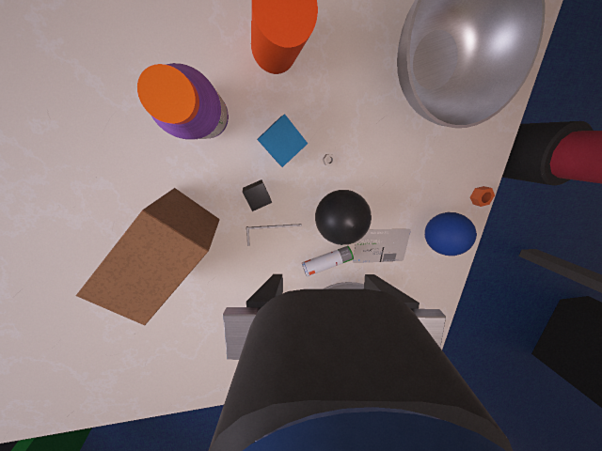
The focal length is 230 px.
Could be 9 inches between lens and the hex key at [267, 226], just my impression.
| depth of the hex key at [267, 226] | 11.8 inches. |
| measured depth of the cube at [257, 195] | 10.3 inches. |
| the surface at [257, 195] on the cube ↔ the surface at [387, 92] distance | 7.7 inches. |
